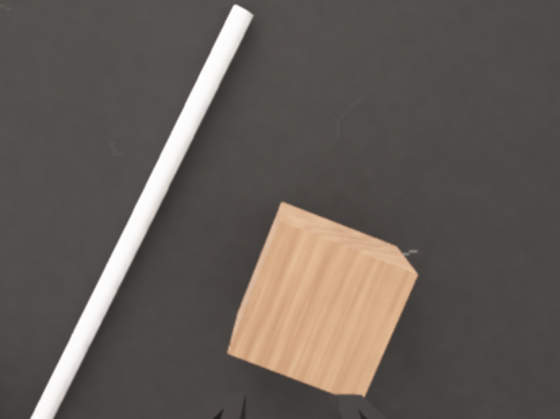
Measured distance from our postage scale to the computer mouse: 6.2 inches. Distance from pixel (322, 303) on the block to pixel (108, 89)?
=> 3.4 inches.
